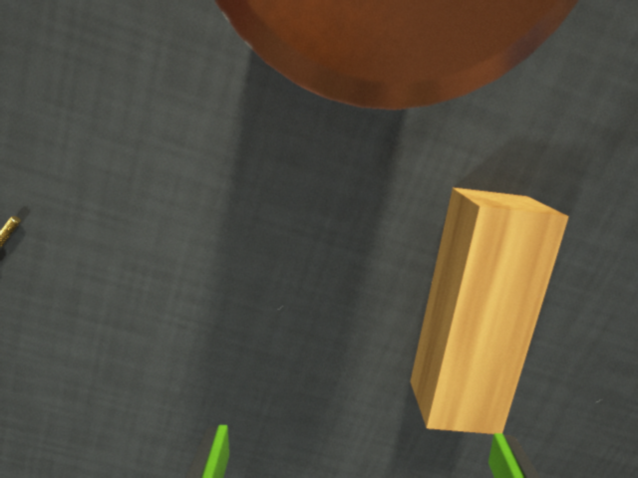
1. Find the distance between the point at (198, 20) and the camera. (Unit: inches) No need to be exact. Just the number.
7
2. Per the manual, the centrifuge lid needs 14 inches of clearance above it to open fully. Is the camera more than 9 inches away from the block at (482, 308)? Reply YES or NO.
NO
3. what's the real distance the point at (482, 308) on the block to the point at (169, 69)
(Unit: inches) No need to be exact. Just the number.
6
